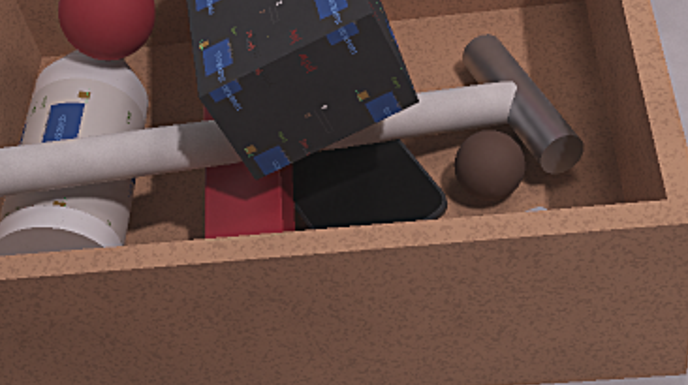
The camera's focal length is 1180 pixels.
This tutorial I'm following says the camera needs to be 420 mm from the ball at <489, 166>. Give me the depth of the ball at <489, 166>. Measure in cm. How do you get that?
Physical size ≈ 3.8 cm
Opposite edges: (465, 190), (514, 141)
Apparent size = sqrt((514 - 465)^2 + (190 - 141)^2) = 69 px
Distance = focal length * physical size / apparent size = 1180 * 3.8 / 69 = 65.0 cm
